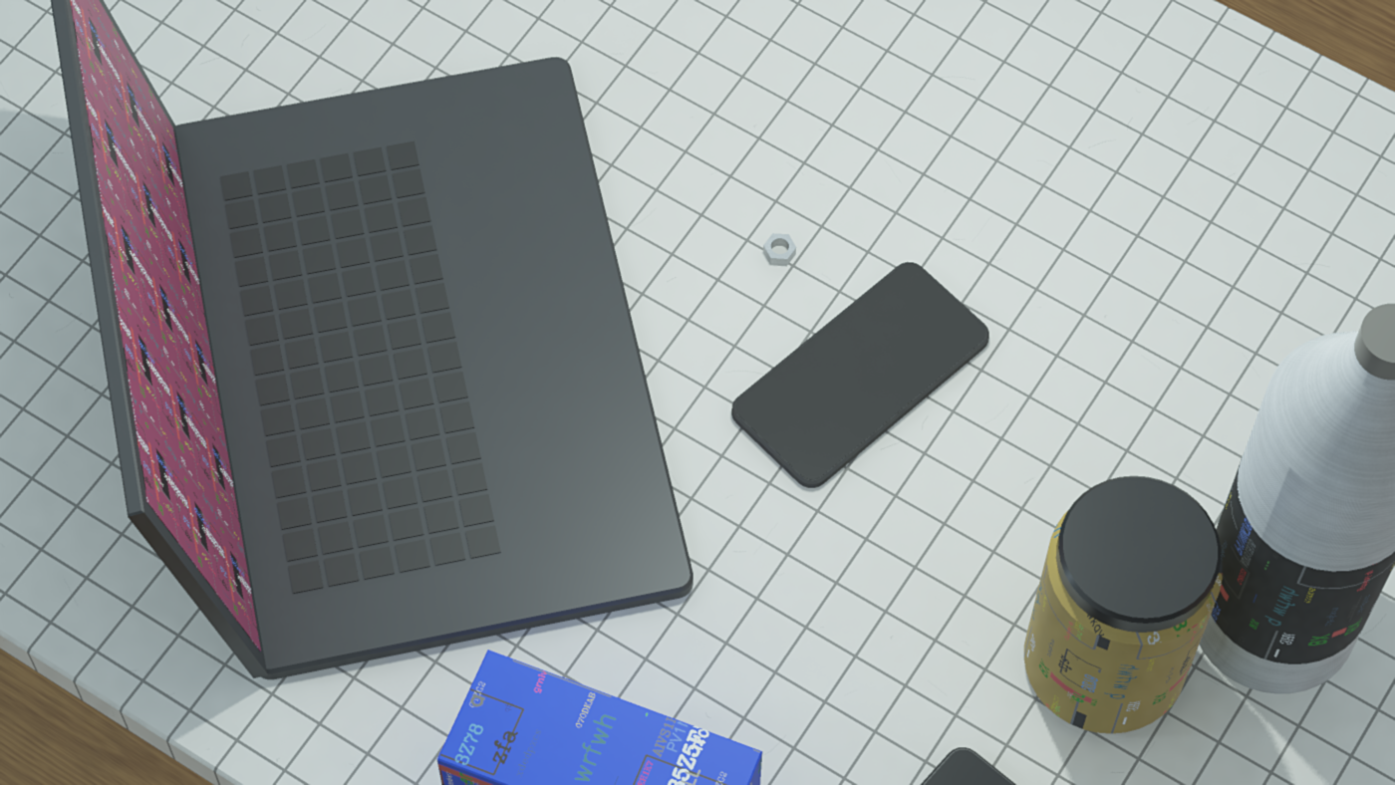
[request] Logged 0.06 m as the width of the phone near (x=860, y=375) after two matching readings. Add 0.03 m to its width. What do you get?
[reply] 0.09 m
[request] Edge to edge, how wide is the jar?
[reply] 0.07 m
